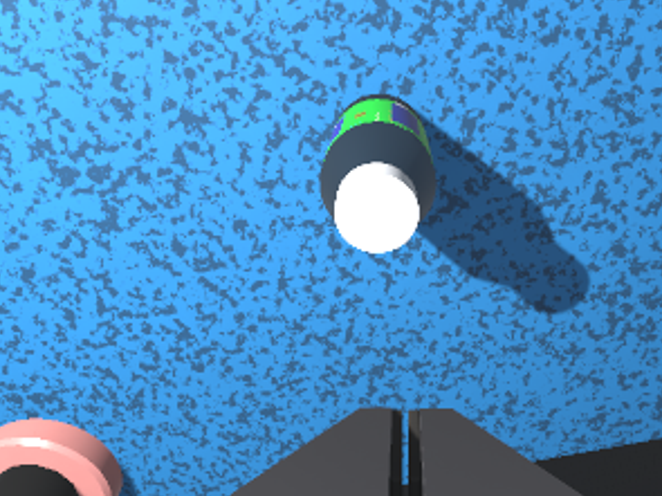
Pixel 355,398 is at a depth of 0.373 metres.
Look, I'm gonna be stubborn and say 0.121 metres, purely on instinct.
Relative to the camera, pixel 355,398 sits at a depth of 0.373 metres.
